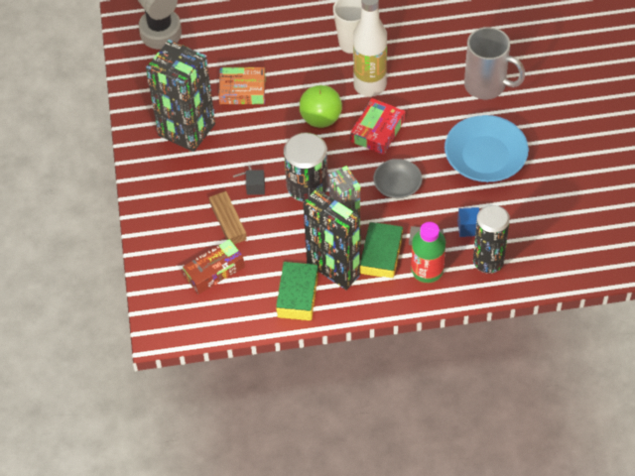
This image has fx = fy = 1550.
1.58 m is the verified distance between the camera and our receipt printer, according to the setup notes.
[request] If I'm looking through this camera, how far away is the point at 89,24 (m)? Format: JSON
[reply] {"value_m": 3.82}
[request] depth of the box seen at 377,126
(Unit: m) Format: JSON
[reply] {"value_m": 2.77}
